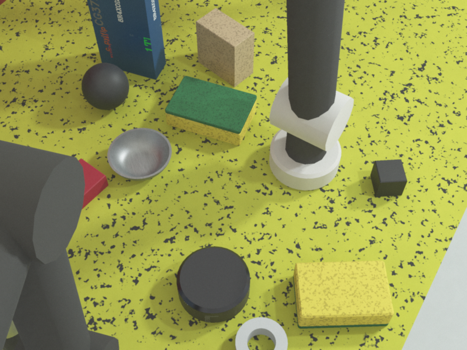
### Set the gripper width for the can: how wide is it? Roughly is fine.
roughly 8 centimetres

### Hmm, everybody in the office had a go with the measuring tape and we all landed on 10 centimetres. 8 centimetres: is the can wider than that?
yes

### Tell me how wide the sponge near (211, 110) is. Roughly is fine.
roughly 9 centimetres

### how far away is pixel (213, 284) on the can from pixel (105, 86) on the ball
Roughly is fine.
roughly 39 centimetres

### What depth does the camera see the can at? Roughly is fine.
roughly 86 centimetres

